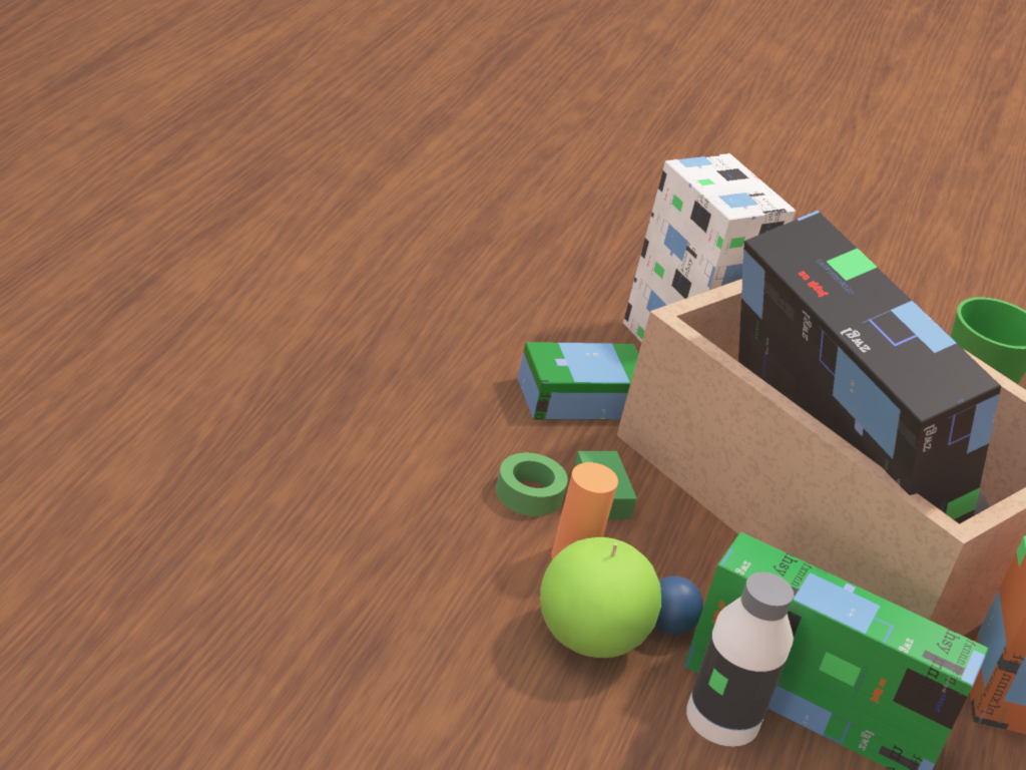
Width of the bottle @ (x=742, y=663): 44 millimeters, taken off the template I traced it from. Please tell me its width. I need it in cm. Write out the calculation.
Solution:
True size = 4.4 cm (as stated)
So the width is 4.4 cm.
